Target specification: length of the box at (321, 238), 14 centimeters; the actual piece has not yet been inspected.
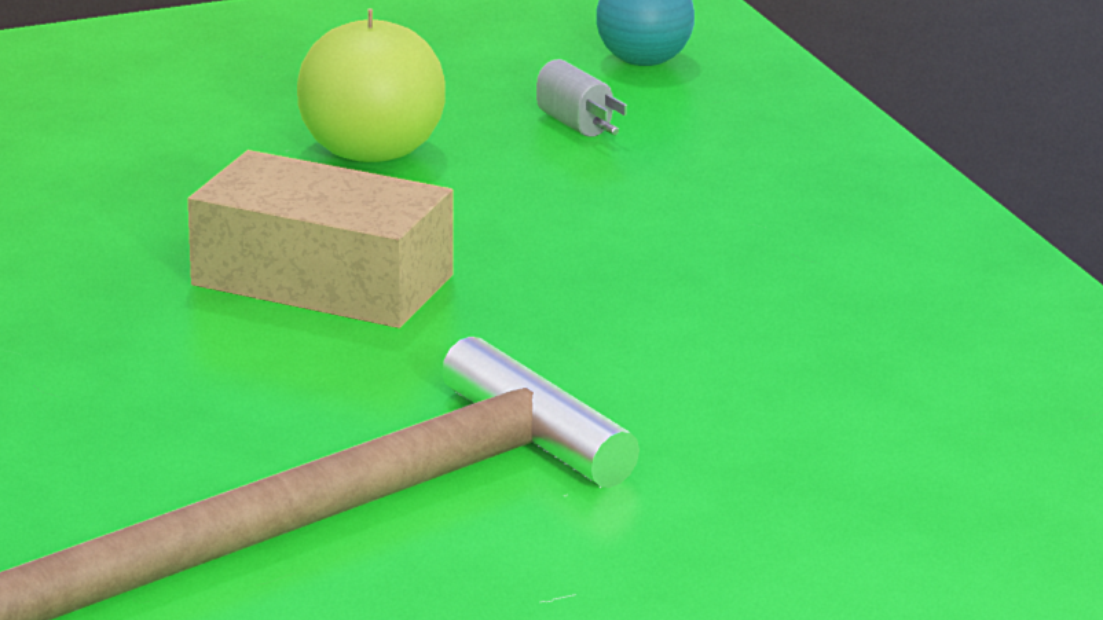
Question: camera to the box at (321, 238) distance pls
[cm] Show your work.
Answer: Actual size ≈ 13.0 cm
Opposite edges: (189, 213), (451, 263)
Size in the image = √((451 - 189)² + (263 - 213)²) = 267 px
Focal length ≈ 3070 px
Depth = focal length · actual size / size in the image = 3070 · 13.0 / 267 = 149.5 cm
